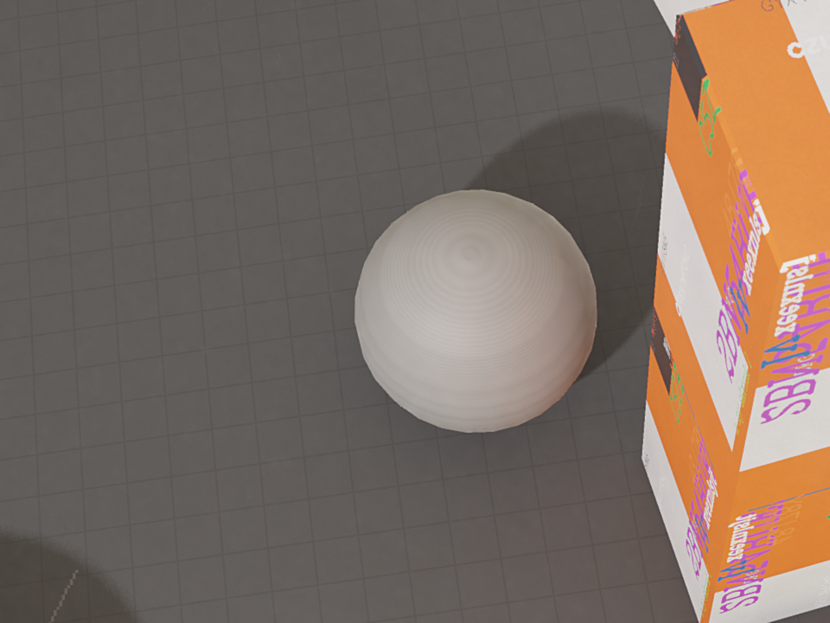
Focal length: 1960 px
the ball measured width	6 cm
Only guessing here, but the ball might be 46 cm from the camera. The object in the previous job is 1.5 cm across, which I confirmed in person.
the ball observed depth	43 cm
